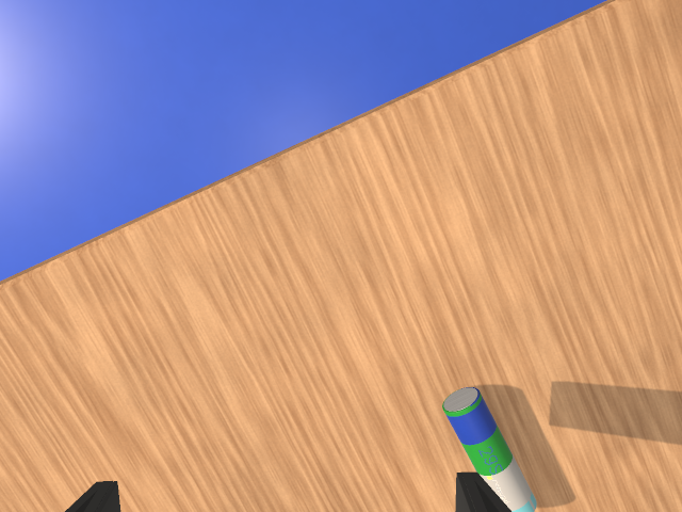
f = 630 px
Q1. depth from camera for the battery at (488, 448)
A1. The camera depth at the battery at (488, 448) is 21.7cm.

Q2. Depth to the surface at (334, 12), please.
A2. The depth of the surface at (334, 12) is 97.5cm.

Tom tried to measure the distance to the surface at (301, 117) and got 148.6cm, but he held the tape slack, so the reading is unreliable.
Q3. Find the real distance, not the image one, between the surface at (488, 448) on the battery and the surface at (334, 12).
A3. The straight-line distance between the surface at (488, 448) on the battery and the surface at (334, 12) is 88.1cm.

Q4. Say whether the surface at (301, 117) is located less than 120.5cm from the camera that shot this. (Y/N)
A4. Y

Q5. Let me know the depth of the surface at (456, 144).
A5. The camera is separated from the surface at (456, 144) by 20.6cm.

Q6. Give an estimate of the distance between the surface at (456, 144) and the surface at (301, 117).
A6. Going straight from the surface at (456, 144) to the surface at (301, 117) covers 83.1cm.

